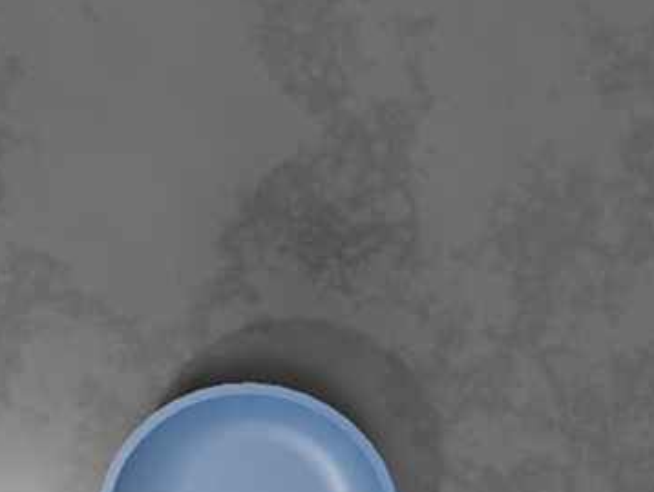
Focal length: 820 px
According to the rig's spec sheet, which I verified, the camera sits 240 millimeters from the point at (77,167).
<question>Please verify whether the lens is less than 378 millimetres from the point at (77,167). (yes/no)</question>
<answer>yes</answer>
